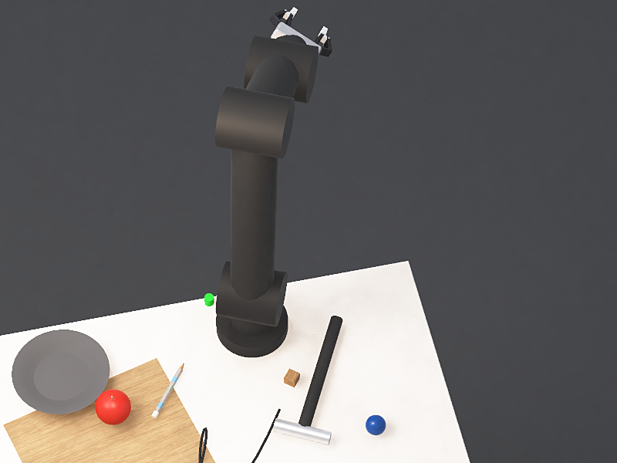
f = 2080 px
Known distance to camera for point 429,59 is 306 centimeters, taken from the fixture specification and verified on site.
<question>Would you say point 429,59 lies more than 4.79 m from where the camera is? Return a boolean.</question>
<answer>False</answer>
